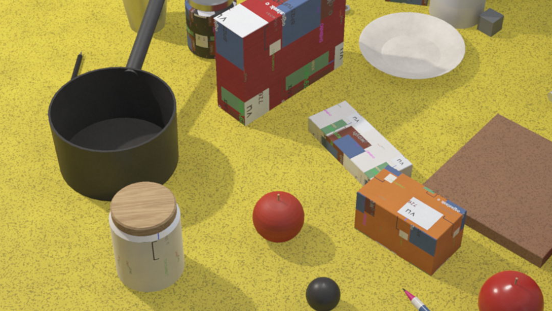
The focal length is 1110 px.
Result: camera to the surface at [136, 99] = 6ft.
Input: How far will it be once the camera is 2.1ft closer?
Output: 3.9ft
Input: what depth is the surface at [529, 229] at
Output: 5.4ft
